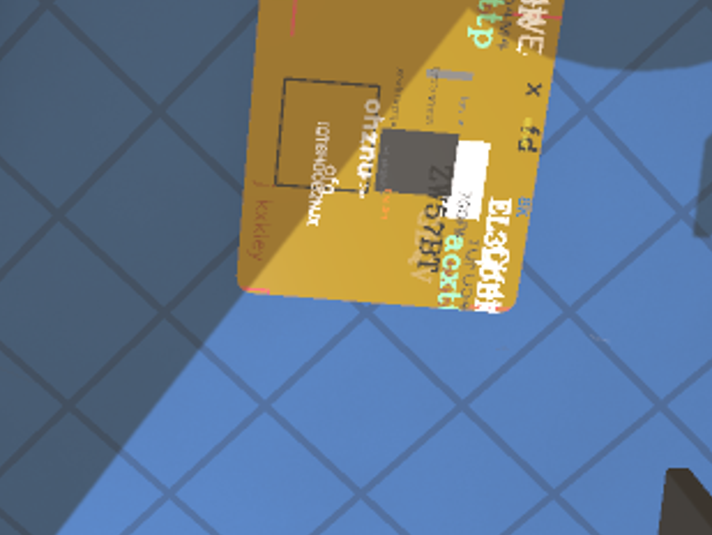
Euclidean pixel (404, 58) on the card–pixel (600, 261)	5.5 cm
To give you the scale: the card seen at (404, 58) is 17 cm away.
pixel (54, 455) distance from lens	18.5 cm
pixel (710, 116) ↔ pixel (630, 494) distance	7.2 cm
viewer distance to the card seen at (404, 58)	17 cm
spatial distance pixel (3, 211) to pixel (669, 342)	12.2 cm
